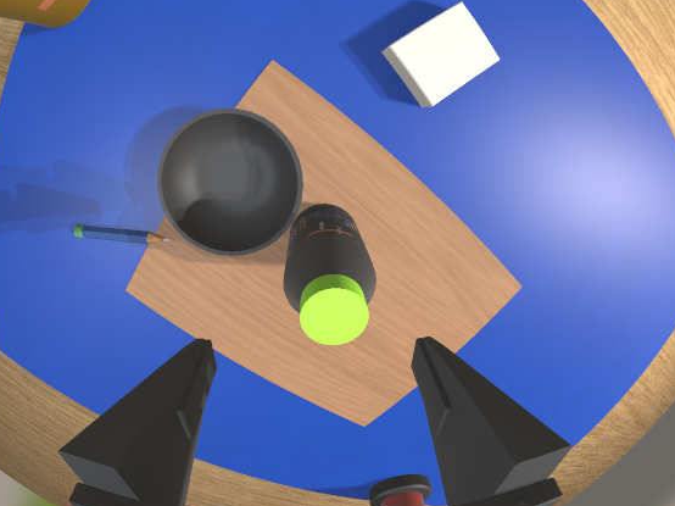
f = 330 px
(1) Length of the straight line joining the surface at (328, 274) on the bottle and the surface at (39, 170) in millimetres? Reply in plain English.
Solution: The segment joining the surface at (328, 274) on the bottle and the surface at (39, 170) has a length of 256 mm.
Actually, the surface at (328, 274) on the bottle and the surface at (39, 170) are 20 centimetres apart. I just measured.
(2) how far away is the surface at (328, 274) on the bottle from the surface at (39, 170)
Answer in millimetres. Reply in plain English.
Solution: From the surface at (328, 274) on the bottle to the surface at (39, 170) it is 200 mm.
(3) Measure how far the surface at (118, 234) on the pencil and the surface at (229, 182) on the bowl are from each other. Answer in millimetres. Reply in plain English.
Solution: The vector from the surface at (118, 234) on the pencil to the surface at (229, 182) on the bowl has a length of 75 mm.
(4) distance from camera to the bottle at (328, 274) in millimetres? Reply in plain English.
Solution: The distance between the lens and the bottle at (328, 274) is 116 mm.
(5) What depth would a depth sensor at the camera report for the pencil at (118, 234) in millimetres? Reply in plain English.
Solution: The distance from the camera to the pencil at (118, 234) is 165 mm.
